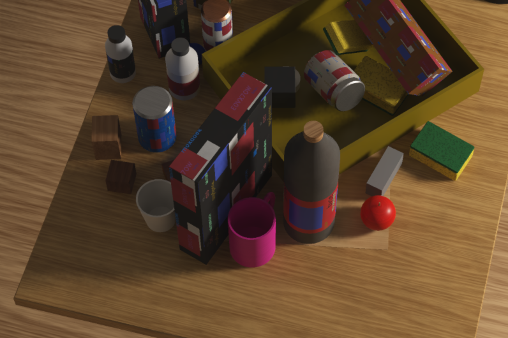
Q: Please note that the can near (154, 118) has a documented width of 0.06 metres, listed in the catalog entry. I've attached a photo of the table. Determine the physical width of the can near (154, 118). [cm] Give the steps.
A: True size: about 6.0 cm (from the question)
No estimate is needed, so the answer is 6.0 cm.
